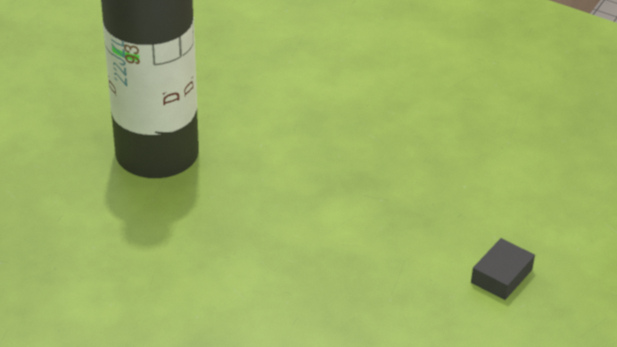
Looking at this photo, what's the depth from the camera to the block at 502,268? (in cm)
96.6 cm
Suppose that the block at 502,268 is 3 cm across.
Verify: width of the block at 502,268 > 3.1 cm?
No
